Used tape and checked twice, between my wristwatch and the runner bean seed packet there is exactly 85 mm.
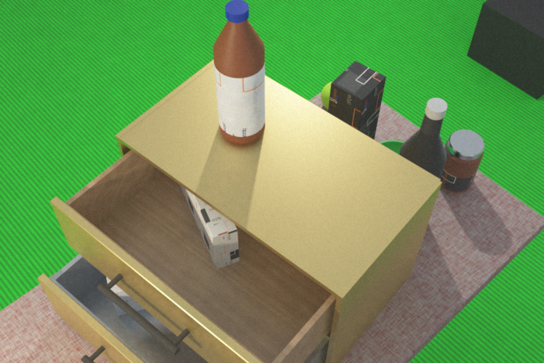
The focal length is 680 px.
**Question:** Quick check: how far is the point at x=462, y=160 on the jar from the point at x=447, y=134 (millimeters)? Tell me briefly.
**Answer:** About 1032 mm apart.

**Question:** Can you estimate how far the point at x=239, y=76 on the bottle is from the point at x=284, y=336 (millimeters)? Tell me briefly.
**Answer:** They're about 369 mm apart.

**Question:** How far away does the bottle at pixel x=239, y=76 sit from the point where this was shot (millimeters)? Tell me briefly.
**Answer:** 903 mm, roughly.

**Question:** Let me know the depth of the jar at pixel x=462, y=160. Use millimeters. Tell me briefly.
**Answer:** About 1213 mm from the camera.

